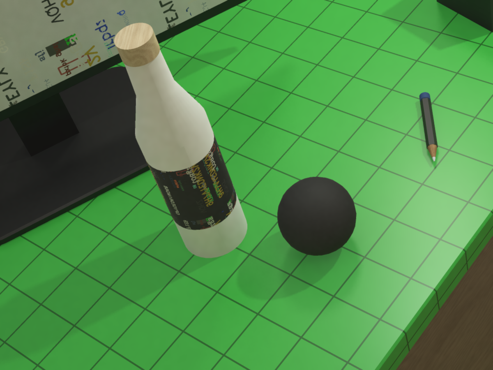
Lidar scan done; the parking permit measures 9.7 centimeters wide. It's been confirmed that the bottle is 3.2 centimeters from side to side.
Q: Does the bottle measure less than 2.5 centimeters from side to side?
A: no
